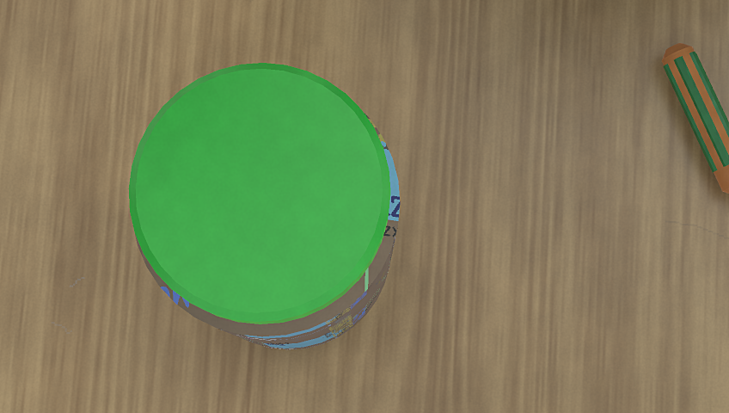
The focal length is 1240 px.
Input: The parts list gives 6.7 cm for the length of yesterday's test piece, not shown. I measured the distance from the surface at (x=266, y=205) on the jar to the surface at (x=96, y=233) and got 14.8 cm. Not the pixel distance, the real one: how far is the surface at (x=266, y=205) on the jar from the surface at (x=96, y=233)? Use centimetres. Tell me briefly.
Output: 14.8 cm
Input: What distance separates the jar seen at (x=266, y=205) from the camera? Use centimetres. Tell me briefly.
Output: 29.3 cm.
